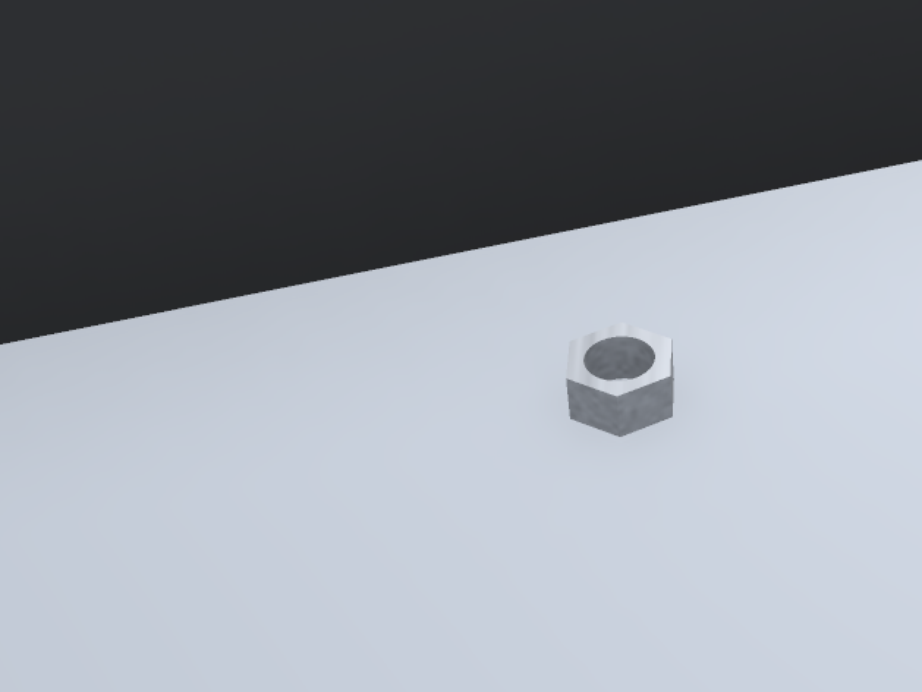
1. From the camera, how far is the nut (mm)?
269
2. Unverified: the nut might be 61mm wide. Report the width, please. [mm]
13
